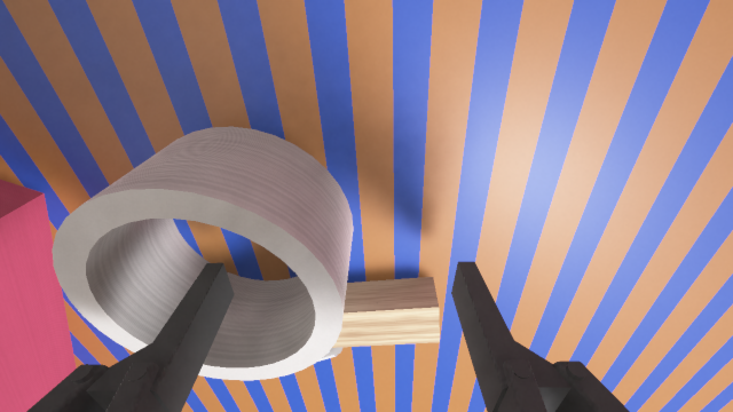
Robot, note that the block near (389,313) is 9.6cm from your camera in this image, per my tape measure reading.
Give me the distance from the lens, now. 9.6cm
